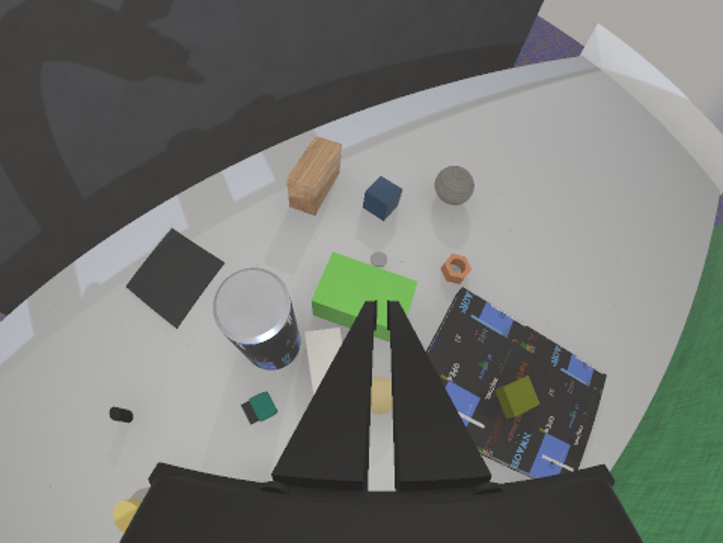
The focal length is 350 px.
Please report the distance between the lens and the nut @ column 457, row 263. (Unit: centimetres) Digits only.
44
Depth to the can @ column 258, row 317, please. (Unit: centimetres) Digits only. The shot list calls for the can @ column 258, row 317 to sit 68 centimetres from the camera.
26.6
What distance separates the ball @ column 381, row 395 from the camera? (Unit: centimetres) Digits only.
32.6
